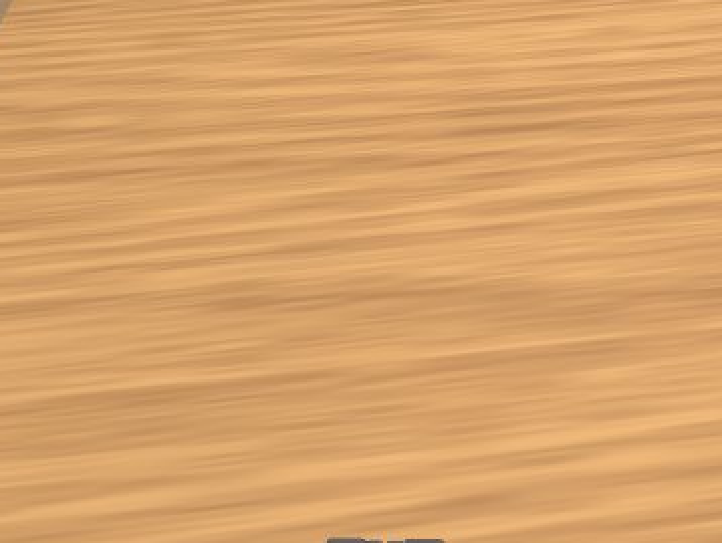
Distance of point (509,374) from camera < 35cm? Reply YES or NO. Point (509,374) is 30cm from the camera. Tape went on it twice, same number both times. YES
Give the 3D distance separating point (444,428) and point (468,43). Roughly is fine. Straight line: 22cm.
